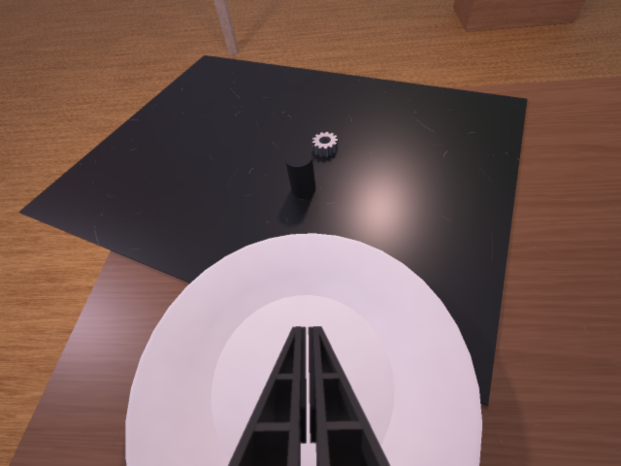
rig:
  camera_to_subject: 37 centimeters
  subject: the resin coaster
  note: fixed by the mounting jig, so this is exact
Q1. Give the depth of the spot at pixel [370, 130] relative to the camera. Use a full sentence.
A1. Measured from the camera, the spot at pixel [370, 130] is 38.4 centimeters away.

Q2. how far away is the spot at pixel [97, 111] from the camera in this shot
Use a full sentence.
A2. The distance from the camera to the spot at pixel [97, 111] is 227.3 centimeters.

